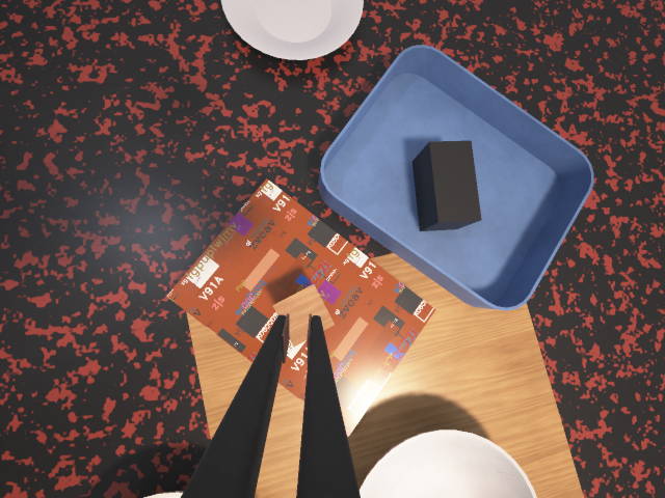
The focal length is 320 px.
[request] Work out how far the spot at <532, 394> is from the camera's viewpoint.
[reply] Roughly 32 centimetres.
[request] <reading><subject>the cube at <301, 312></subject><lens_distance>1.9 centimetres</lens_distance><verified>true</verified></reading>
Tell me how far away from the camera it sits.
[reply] I think there's been a mix-up: it looks like 25.6 centimetres, not 1.9 centimetres.
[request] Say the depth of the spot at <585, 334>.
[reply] Roughly 33.3 centimetres.
